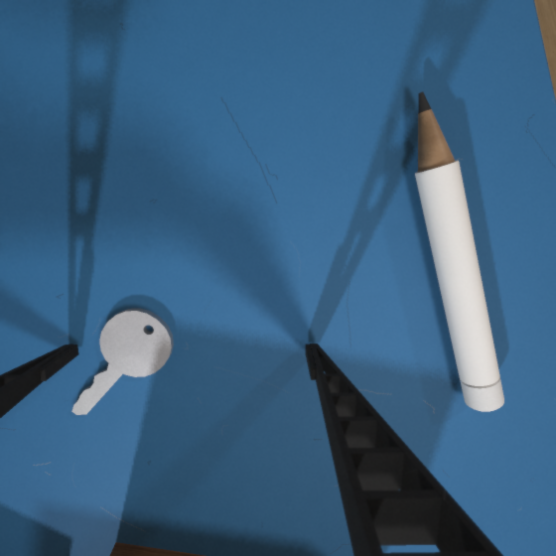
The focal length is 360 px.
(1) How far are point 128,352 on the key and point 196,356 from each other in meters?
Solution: 0.026 meters.
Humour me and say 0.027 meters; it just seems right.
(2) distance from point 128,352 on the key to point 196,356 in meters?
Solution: 0.026 meters.
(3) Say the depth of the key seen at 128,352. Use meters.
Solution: 0.144 meters.
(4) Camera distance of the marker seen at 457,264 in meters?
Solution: 0.129 meters.
